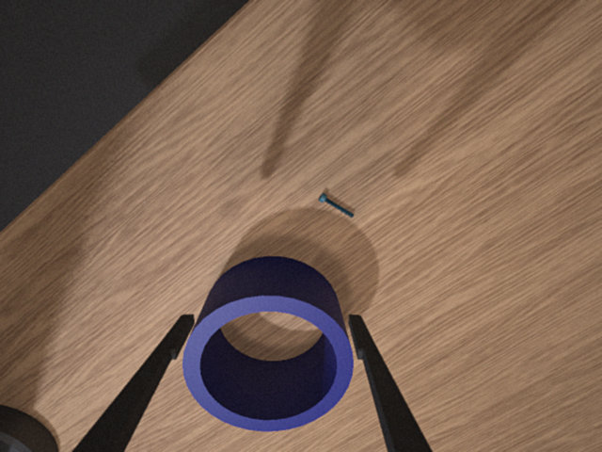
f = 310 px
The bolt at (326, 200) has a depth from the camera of 18.8 cm.
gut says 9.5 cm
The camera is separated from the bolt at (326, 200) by 18.8 cm.
